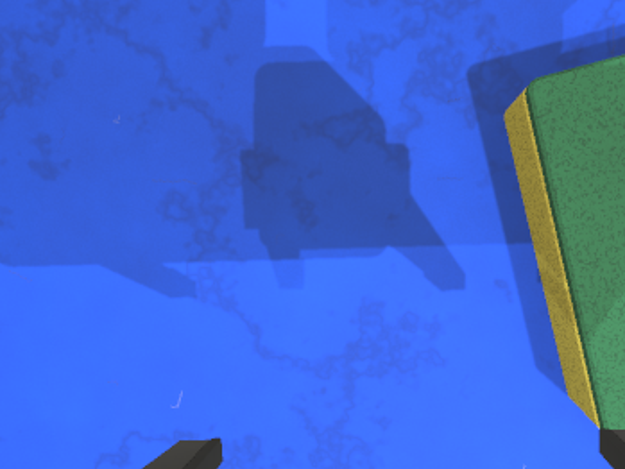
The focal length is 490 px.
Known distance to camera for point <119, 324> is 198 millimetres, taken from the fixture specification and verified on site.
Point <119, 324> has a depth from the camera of 198 millimetres.
